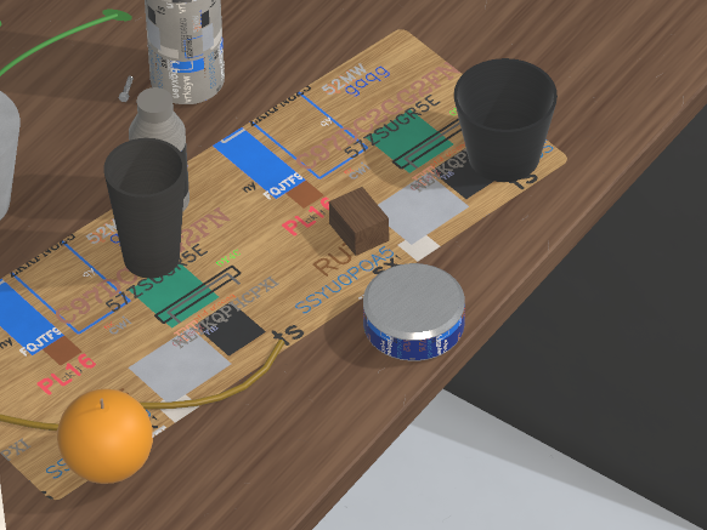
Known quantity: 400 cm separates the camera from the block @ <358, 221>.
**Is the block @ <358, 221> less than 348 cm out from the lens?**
nope

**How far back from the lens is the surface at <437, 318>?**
390 cm

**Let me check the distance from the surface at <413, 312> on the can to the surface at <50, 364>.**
37 cm

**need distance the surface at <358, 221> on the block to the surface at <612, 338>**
91 cm

